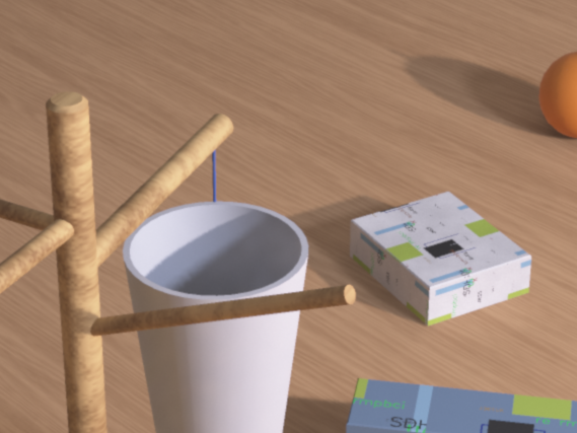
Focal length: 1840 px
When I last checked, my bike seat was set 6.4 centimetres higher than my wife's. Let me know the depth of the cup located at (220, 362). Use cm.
79.5
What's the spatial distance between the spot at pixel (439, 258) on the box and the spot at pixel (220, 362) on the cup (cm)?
32.3
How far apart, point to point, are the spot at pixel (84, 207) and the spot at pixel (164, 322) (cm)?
5.6
